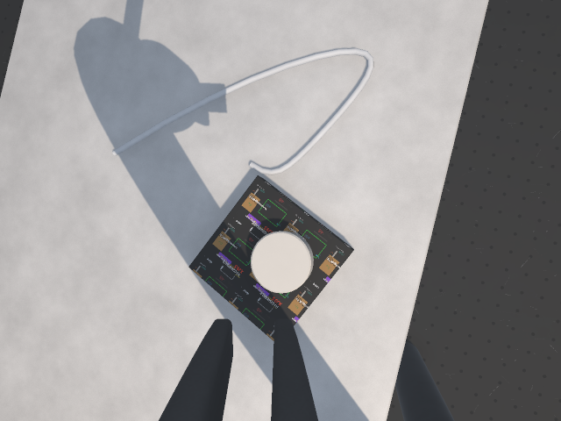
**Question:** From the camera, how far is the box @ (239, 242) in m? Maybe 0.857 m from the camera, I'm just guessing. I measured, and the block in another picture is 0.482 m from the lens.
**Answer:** ~0.4 m

